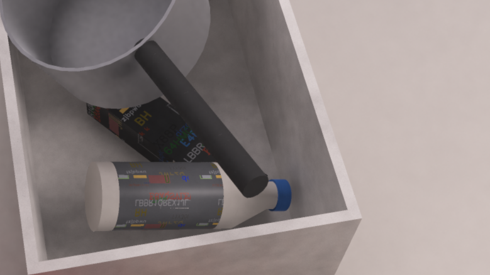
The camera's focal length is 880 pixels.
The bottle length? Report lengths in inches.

~7 inches.

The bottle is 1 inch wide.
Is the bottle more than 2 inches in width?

No.

